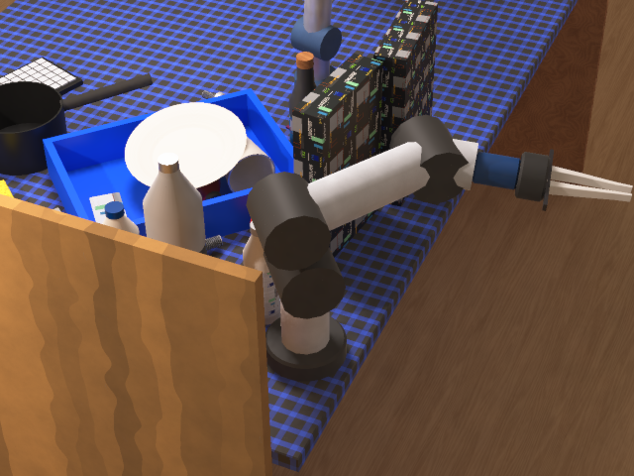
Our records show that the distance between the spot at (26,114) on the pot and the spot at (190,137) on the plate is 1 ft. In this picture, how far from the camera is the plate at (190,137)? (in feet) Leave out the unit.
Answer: 6.3
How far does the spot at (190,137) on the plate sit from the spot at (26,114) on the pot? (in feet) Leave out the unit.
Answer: 1
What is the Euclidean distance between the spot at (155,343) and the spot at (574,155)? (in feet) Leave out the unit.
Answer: 5.7
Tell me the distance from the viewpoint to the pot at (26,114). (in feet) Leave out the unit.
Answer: 6.7
